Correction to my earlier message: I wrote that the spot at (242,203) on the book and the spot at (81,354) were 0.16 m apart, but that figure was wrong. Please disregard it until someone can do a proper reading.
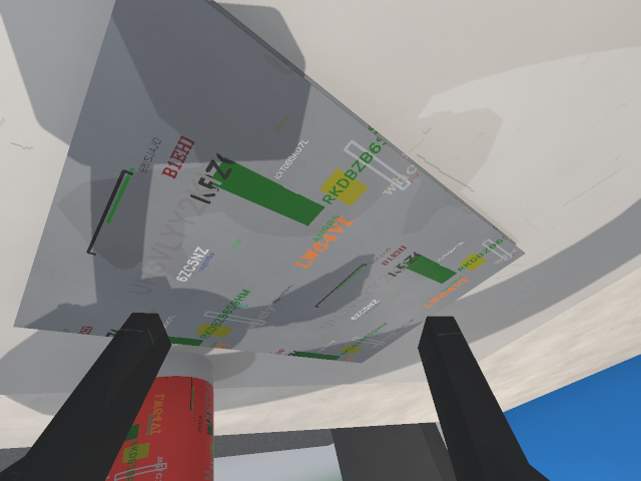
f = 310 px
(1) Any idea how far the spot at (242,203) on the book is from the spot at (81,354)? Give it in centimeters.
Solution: 13.7 cm
